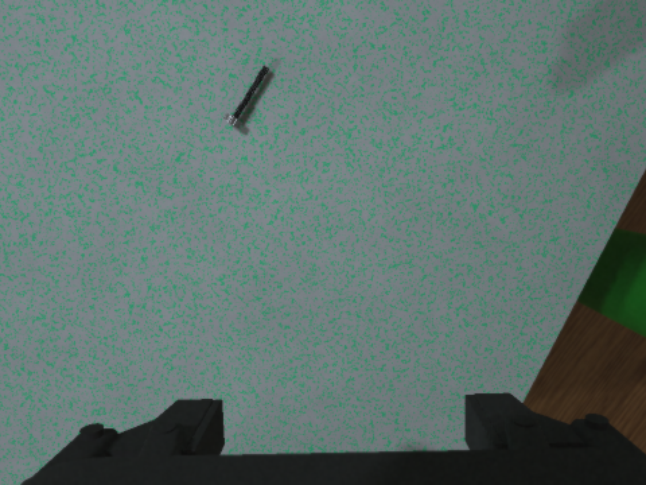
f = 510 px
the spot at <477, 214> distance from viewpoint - 267 mm.
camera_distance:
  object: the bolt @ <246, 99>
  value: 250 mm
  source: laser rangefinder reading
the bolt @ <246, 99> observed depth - 250 mm.
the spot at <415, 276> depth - 269 mm.
